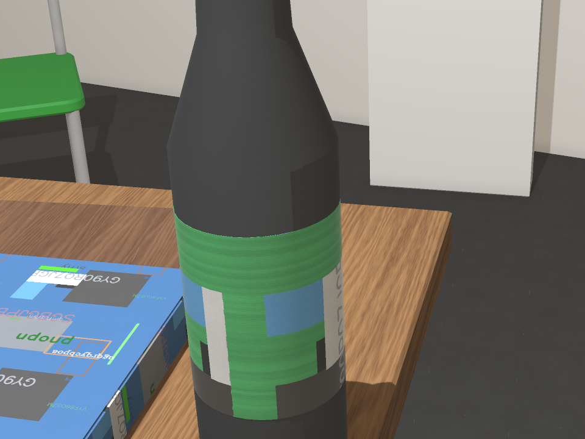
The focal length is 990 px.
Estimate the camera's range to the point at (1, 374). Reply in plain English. Seen from the camera, the point at (1, 374) lies at a depth of 0.427 m.
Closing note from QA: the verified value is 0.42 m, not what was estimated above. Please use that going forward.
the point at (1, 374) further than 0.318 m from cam Yes
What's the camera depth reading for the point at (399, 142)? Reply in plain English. Along the camera's viewing axis, the point at (399, 142) is 2.708 m out.
